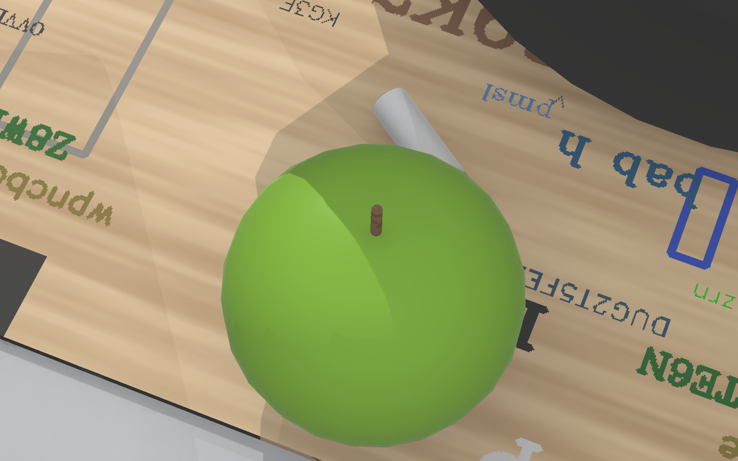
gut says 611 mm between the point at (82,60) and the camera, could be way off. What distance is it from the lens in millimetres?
477 mm
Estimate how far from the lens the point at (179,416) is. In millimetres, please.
433 mm
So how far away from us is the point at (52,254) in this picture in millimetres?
450 mm
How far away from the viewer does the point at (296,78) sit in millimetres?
476 mm
